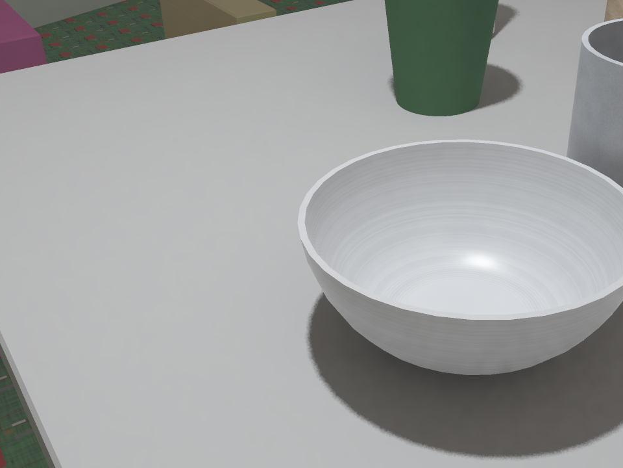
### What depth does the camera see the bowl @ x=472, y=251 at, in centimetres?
40.7 cm

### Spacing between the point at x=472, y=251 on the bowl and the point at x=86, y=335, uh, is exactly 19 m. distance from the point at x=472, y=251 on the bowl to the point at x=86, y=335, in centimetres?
I think there's been a mix-up: it looks like 18.9 cm, not 19 m.

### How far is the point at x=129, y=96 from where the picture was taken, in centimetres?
62.8 cm

